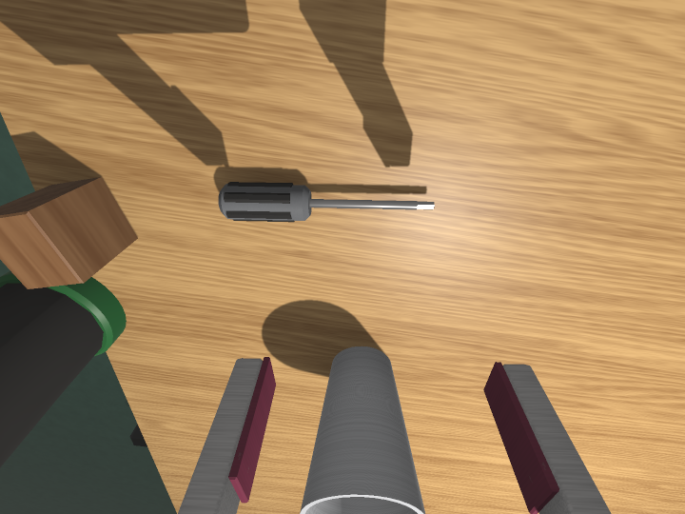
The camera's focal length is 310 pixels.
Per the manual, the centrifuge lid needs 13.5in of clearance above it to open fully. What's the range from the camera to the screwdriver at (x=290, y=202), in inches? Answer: Close to 6.9in.
